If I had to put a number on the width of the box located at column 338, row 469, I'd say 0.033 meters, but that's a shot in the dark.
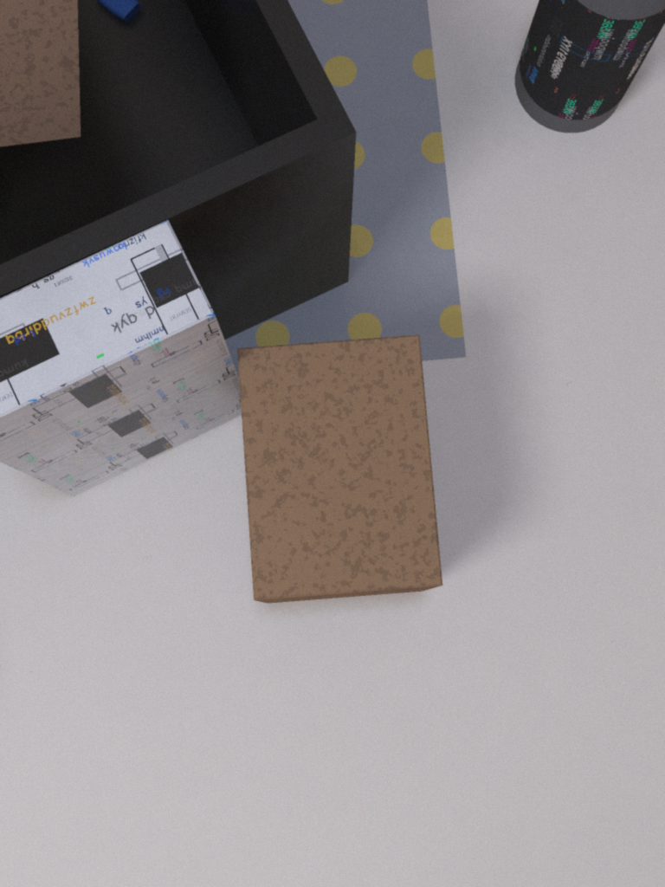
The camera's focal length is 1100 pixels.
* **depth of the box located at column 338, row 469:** 0.432 meters.
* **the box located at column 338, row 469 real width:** 0.073 meters.
